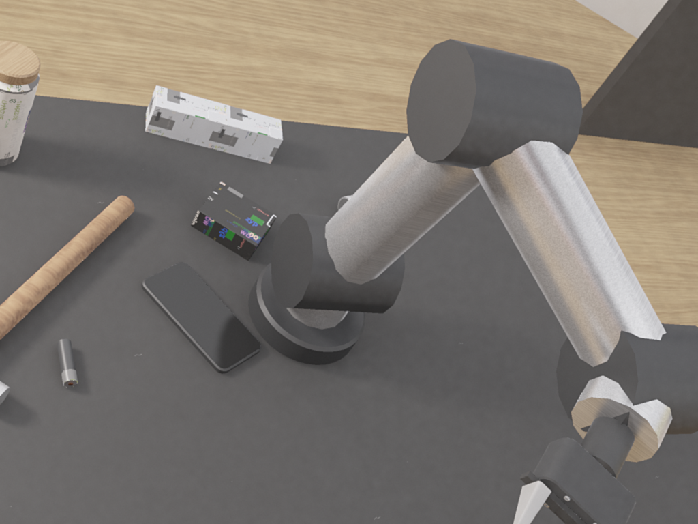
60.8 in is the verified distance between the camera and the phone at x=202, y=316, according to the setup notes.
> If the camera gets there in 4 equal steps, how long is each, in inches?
15.2 in
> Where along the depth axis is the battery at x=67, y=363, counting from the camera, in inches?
54.1 in
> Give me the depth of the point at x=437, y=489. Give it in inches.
60.6 in
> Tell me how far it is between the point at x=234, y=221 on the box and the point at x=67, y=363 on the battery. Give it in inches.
16.3 in
